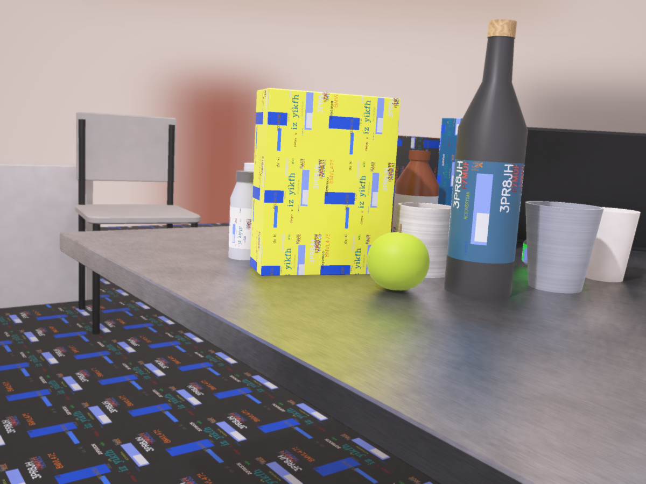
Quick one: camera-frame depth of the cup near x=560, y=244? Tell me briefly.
Close to 30.3 inches.
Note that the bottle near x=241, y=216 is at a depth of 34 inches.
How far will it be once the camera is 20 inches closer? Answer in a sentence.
Going by the figure you gave, it's 14 inches.
